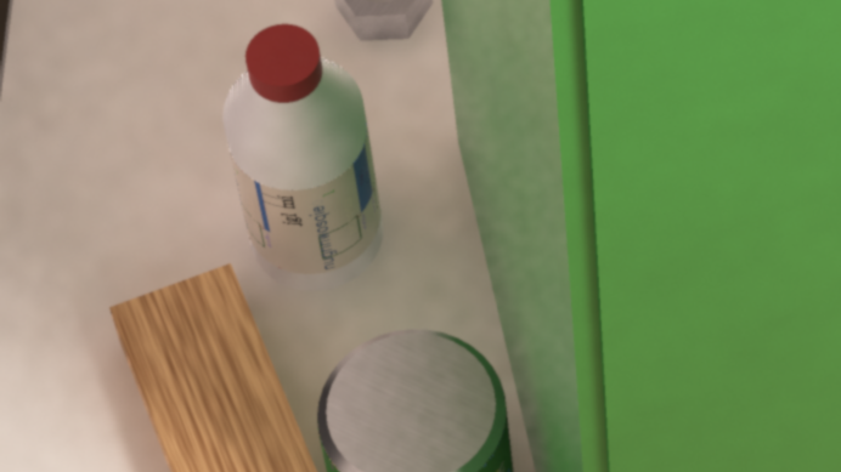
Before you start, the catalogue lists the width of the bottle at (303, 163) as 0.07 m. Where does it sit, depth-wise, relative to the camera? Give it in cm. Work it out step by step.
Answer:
Real size ≈ 7.0 cm (your figure)
Endpoints: (234, 170), (370, 143)
Apparent size = √((370 − 234)² + (170 − 143)²) = 139 px
Focal length ≈ 3520 px
Distance = focal length × real size / apparent size = 3520 × 7.0 / 139 = 177.3 cm
